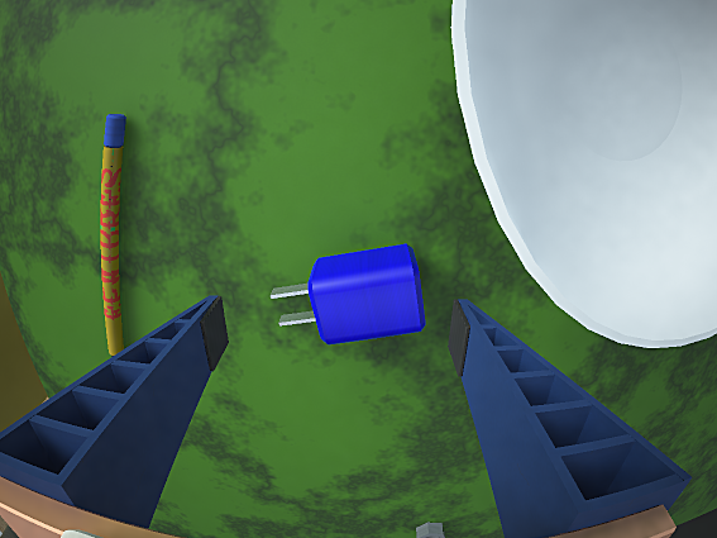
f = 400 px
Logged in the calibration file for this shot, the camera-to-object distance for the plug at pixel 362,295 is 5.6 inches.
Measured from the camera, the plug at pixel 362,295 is 5.6 inches away.
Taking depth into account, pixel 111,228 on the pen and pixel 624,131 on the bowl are 9 inches apart.
